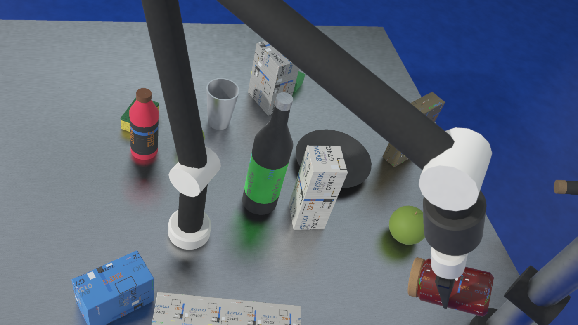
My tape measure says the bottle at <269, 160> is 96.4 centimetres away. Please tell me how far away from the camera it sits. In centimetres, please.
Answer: 96.4 centimetres
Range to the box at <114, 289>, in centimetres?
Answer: 84.5 centimetres
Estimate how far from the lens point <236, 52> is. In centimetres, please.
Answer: 140.3 centimetres
